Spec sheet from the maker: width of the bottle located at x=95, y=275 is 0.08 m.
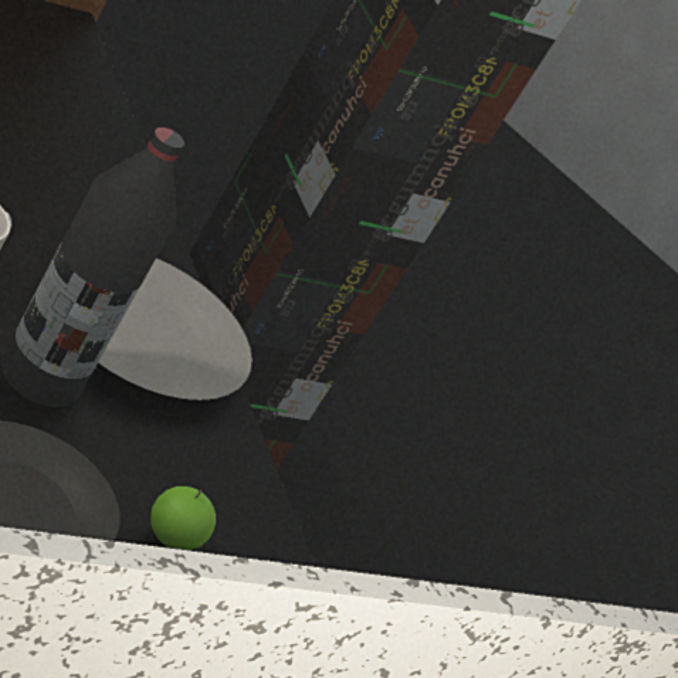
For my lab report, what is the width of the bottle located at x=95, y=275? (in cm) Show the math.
Physical size ≈ 8.0 cm, as given
So the width is 8.0 cm.
